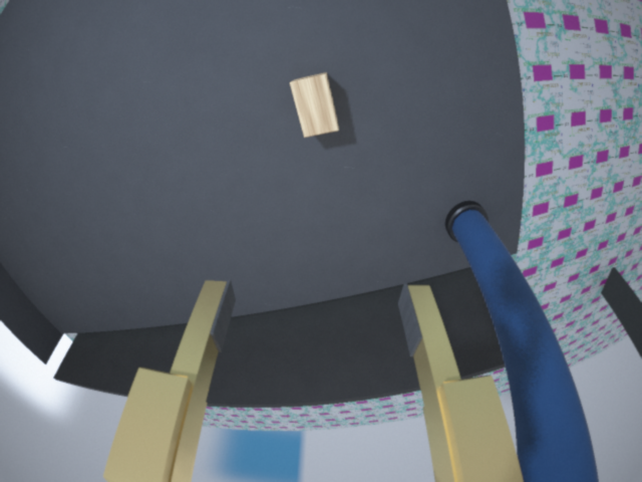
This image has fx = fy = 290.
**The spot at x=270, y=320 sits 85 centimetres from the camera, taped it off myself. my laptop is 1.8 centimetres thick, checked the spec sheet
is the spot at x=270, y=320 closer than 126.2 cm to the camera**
yes

